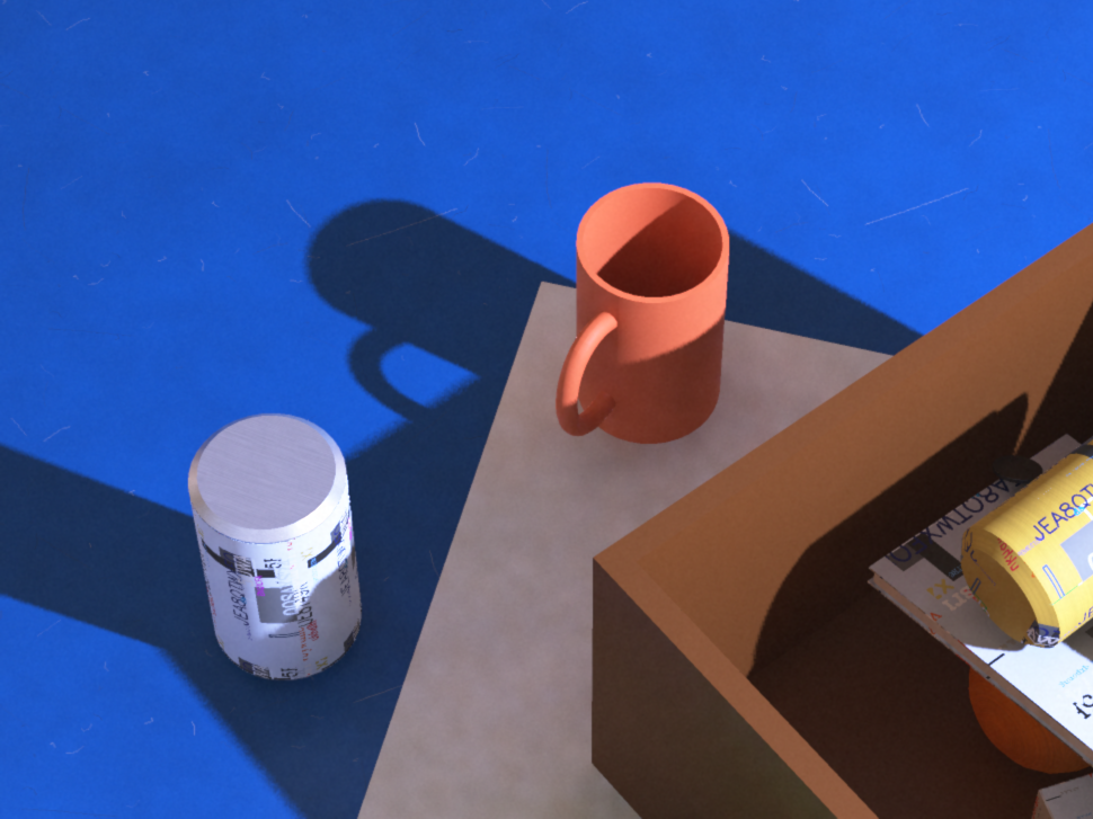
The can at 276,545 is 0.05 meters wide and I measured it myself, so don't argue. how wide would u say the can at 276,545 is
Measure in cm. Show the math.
True size ≈ 5.0 cm, as given
There's nothing to calculate: the width is 5.0 cm.
